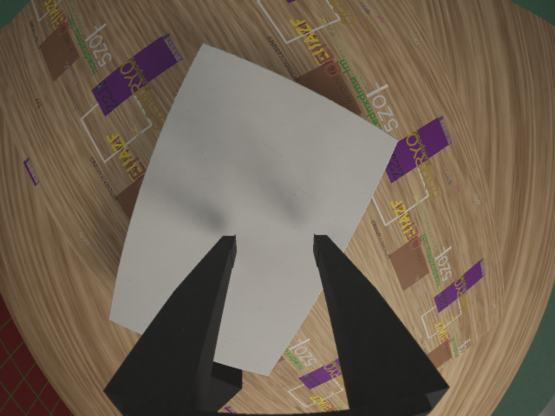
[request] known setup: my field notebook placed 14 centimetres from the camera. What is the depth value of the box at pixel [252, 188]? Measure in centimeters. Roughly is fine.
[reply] 17 centimetres
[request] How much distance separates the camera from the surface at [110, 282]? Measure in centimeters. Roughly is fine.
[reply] 22 centimetres
